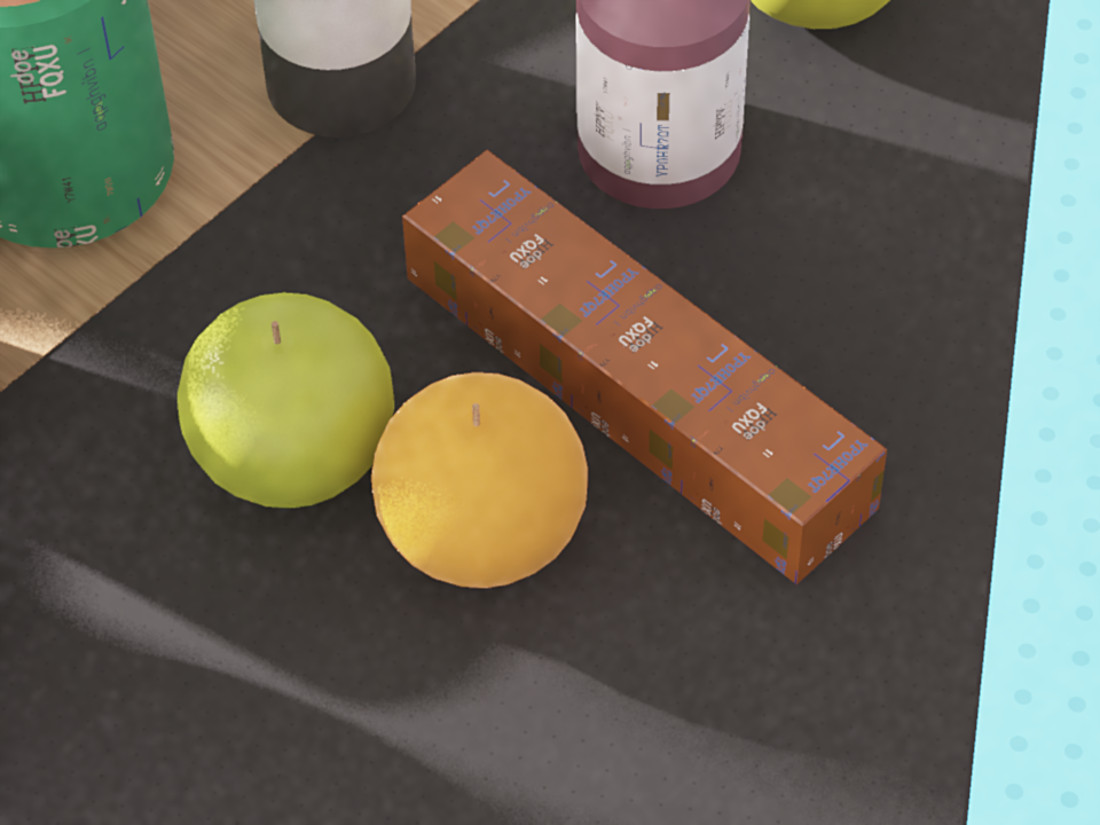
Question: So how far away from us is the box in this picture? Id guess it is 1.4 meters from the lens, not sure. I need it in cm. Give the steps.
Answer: Real size ~ 20.1 cm
Endpoints: (431, 194), (856, 528)
Size in pixels = sqrt((856 - 431)**2 + (528 - 194)**2) = 541 px
Focal length ~ 2990 px
Depth = focal length * real size / size in pixels = 2990 * 20.1 / 541 = 111.1 cm
